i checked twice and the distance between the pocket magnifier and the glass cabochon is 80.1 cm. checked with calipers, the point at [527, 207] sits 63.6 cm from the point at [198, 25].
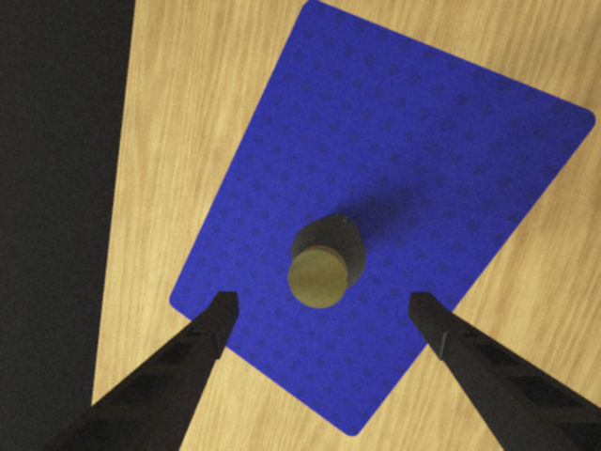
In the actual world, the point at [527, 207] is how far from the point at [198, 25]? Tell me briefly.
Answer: It comes to 63.6 cm.
